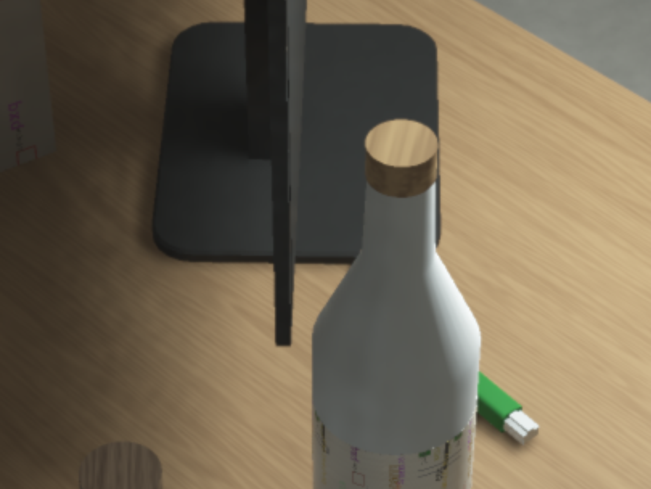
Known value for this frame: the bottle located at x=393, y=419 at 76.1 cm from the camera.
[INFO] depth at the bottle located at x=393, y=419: 76.1 cm
